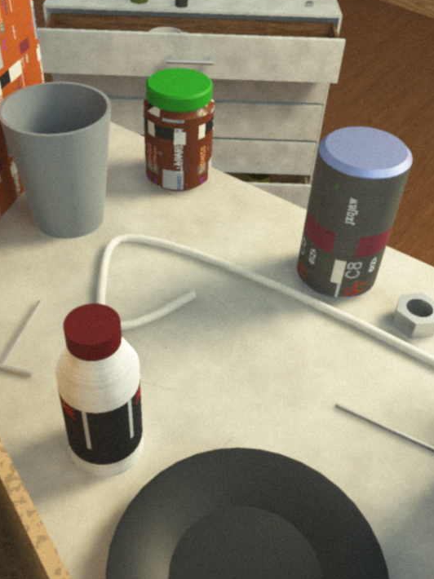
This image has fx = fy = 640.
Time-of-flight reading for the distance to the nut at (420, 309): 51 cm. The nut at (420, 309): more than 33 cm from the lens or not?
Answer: Yes.
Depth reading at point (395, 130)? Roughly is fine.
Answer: 249 cm.
